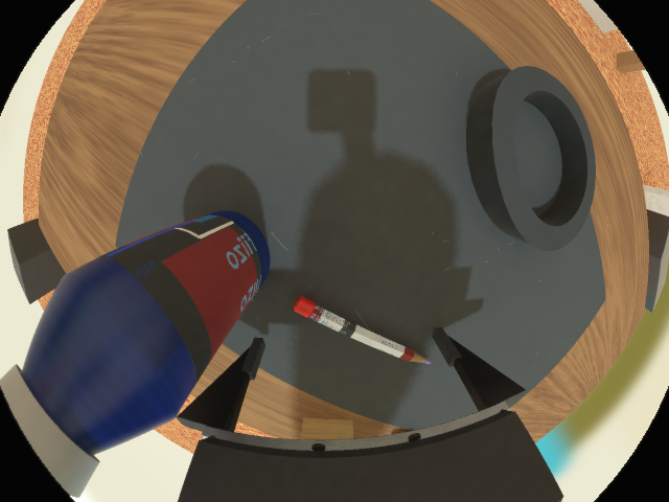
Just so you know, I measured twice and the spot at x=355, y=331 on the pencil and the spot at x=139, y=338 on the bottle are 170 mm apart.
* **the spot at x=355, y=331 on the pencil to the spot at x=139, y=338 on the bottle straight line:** 170 mm
